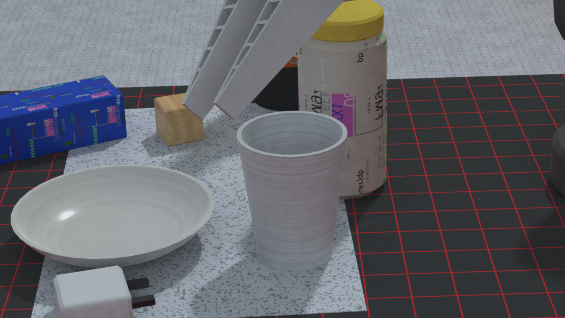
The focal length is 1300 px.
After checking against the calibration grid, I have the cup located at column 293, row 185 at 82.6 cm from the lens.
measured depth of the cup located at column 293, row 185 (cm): 82.6
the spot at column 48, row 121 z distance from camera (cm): 102.7
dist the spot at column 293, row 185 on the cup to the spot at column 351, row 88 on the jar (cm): 11.5
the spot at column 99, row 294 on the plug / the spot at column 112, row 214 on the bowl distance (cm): 14.2
